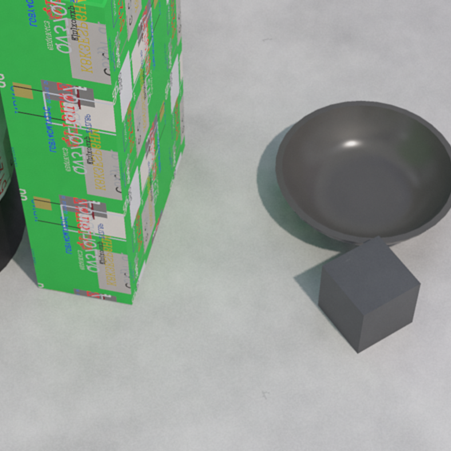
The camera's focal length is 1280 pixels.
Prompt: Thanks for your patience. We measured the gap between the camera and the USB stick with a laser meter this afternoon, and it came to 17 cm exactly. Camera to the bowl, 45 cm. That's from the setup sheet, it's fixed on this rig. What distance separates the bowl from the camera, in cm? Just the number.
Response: 45

